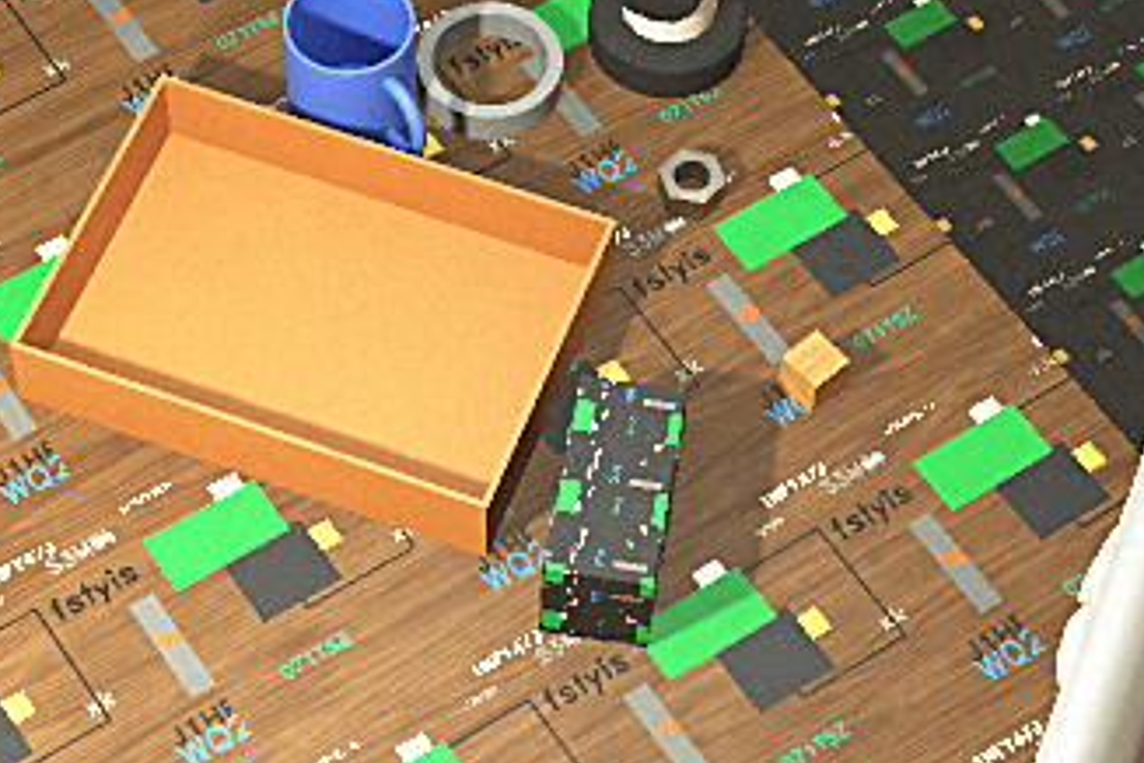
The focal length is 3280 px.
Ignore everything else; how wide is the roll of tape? 0.09 m
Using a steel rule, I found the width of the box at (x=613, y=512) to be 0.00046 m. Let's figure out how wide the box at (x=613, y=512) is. I think there's been a mix-up: it looks like 0.06 m, not 0.00046 m.
